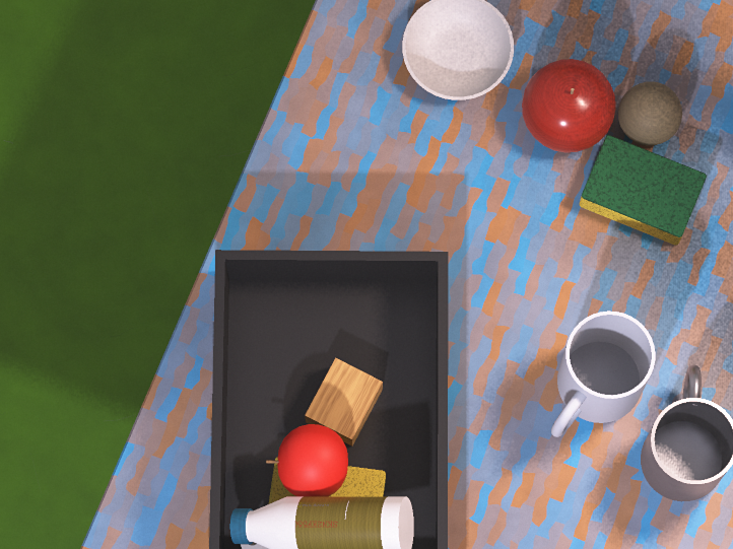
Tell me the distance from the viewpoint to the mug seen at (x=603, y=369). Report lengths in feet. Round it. 8
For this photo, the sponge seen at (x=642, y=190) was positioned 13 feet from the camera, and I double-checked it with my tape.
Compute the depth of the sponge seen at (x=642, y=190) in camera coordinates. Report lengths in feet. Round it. 13
